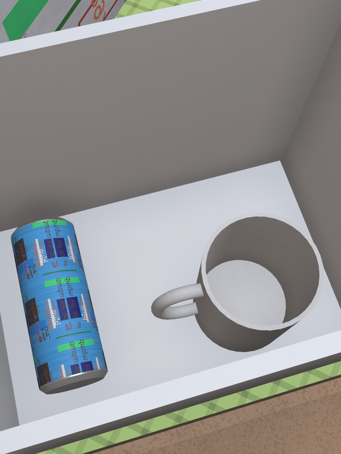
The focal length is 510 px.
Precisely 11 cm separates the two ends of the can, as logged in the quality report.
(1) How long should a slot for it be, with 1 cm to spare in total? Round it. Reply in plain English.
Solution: Going by the figure you gave, it's 12 cm.
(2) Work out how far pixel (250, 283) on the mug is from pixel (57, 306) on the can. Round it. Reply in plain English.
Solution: Going straight from pixel (250, 283) on the mug to pixel (57, 306) on the can covers 13 cm.
